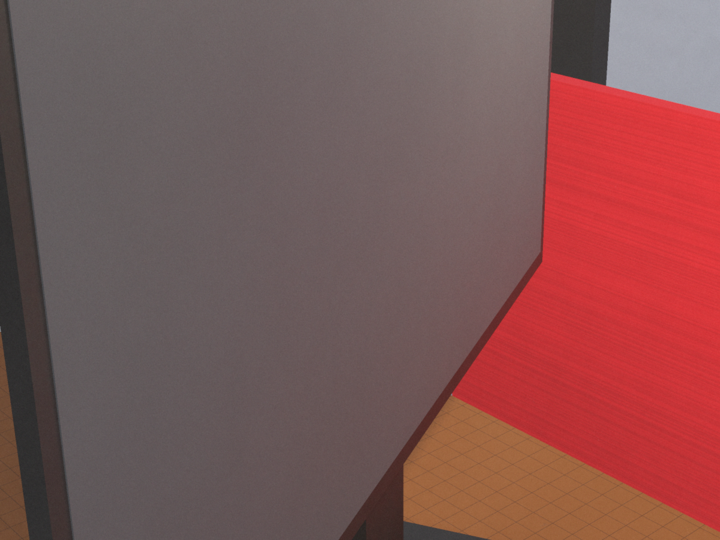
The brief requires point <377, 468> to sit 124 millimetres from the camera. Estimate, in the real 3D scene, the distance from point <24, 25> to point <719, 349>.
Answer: The 3D distance between point <24, 25> and point <719, 349> comes to 997 millimetres.
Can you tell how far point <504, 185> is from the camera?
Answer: In camera coordinates, point <504, 185> has a depth of 773 millimetres.
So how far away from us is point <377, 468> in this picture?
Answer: The distance between the lens and point <377, 468> is 621 millimetres.
